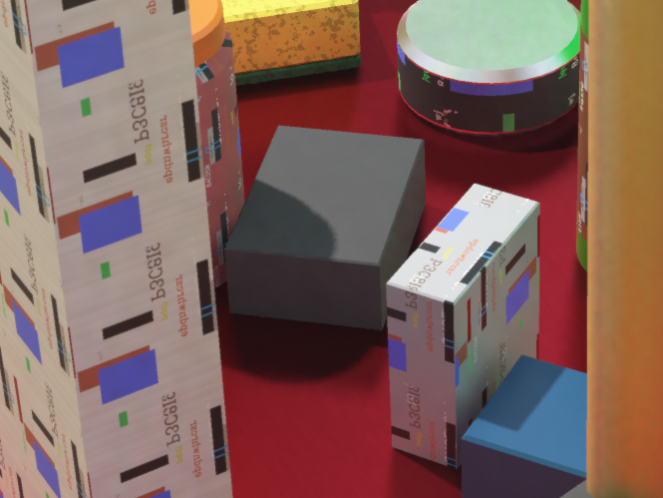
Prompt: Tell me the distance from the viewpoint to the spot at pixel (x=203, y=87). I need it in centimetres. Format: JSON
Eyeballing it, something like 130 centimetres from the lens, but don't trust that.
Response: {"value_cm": 99.2}

